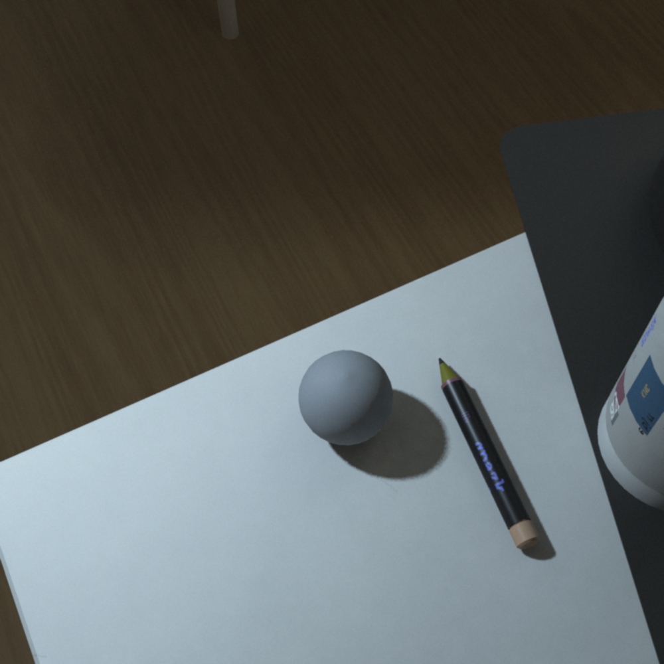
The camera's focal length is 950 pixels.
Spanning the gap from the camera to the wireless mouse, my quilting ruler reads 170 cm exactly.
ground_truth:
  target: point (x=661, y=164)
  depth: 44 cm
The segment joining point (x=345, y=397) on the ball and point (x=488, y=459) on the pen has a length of 7 cm.
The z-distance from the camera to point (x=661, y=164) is 44 cm.
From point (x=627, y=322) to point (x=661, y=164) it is 8 cm.
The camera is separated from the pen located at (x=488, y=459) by 38 cm.
